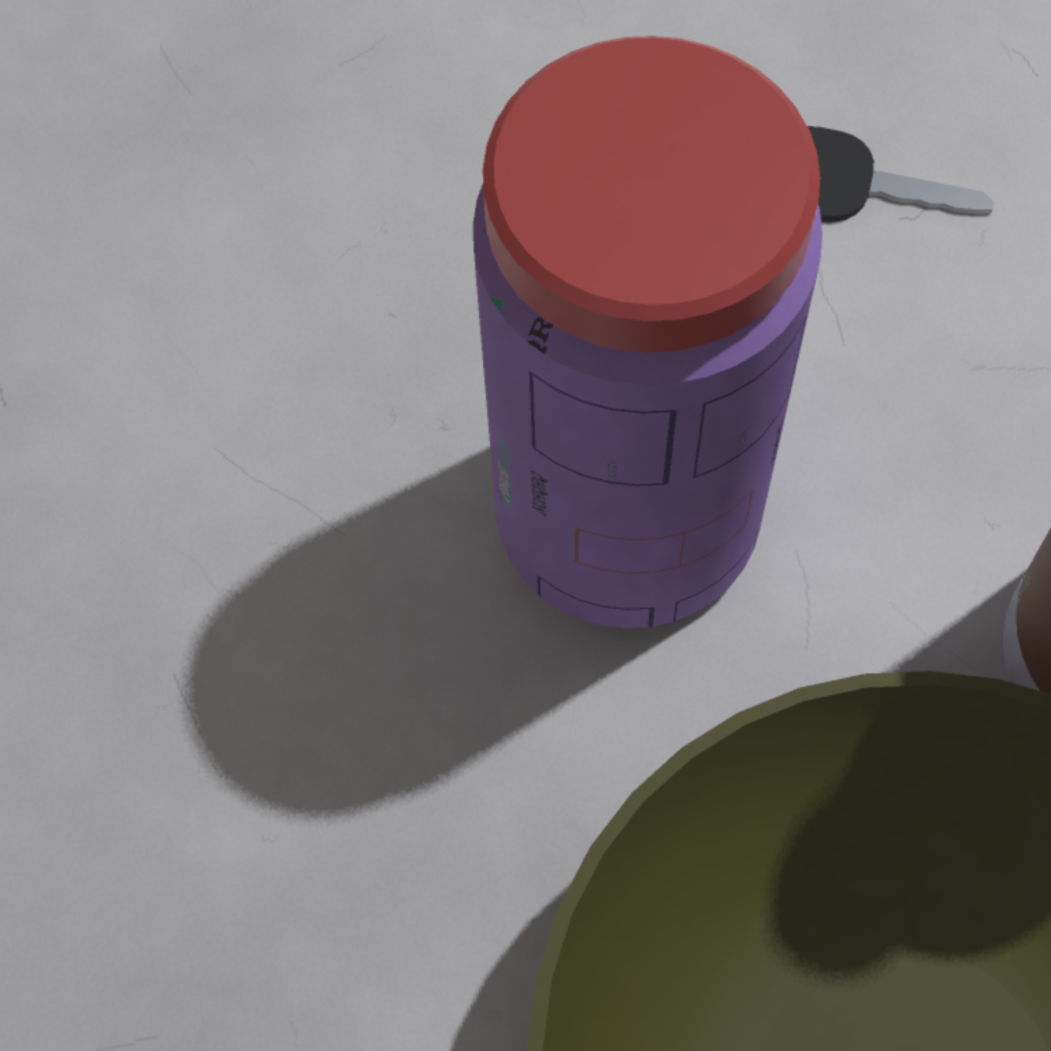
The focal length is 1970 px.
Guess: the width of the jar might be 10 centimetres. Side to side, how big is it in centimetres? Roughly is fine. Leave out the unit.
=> 6
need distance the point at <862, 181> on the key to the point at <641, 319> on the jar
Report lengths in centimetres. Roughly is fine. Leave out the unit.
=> 20
